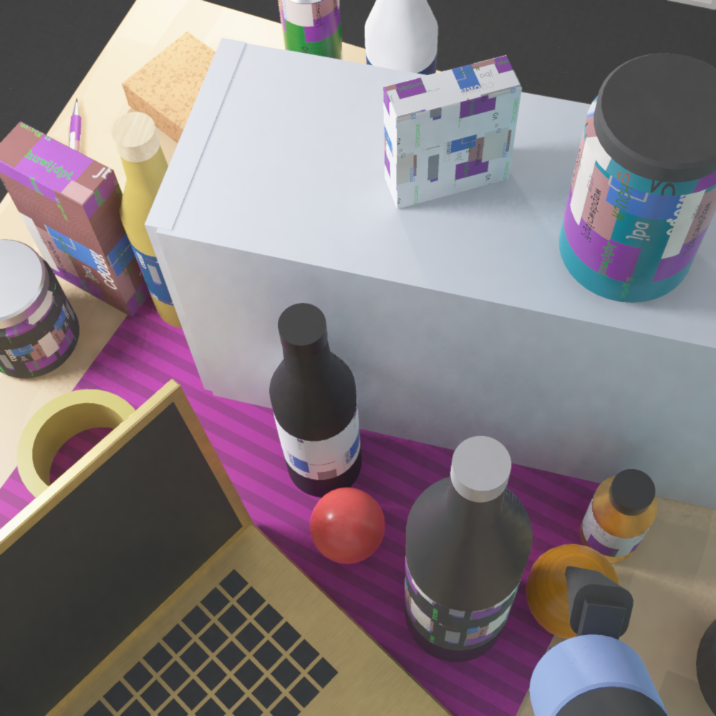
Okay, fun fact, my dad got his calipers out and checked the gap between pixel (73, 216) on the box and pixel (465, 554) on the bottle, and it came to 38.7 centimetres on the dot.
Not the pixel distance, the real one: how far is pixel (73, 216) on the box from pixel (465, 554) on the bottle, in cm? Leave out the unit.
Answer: 38.7
